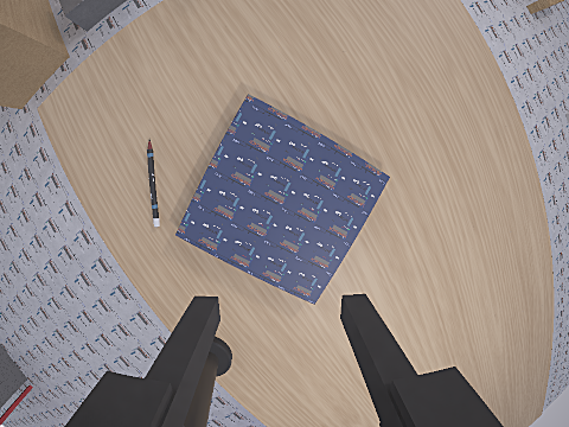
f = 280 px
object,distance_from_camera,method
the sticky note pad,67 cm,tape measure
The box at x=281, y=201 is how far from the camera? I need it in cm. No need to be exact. 39 cm from the camera.
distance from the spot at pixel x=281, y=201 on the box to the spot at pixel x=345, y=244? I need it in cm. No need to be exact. That's roughly 12 cm.
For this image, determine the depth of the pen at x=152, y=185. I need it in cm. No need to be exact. Close to 39 cm.
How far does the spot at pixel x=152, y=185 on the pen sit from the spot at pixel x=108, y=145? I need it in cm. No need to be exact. Just about 11 cm.
